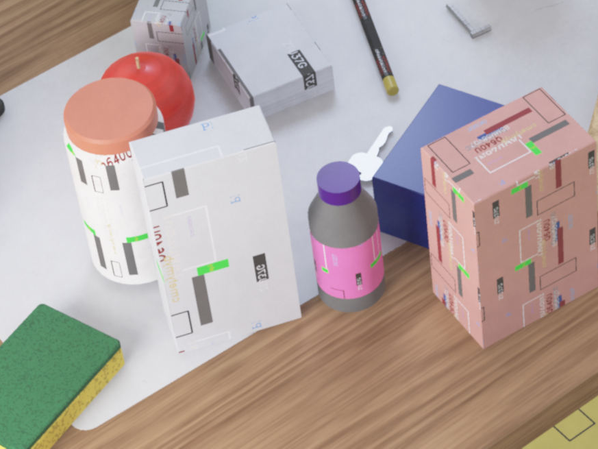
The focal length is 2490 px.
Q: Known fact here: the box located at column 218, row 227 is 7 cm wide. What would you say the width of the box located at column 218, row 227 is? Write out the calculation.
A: True size = 7.0 cm (as stated)
There's nothing to calculate: the width is 7.0 cm.
